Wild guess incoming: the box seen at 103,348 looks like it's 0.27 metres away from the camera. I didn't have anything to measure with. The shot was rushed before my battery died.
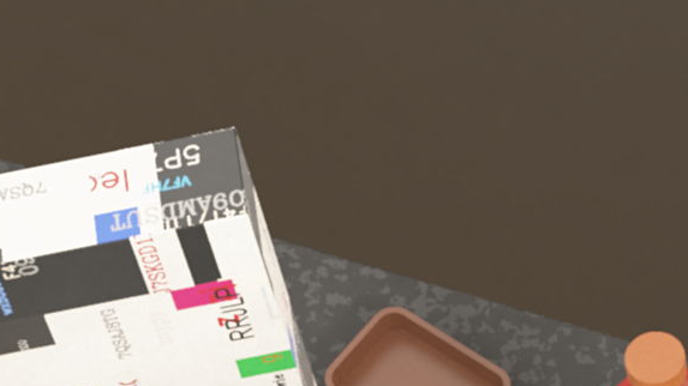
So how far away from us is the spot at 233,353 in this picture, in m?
1.96 metres
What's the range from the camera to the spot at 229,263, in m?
1.89 metres
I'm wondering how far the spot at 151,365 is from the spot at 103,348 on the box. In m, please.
0.03 metres
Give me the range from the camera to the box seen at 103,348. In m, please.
1.94 metres
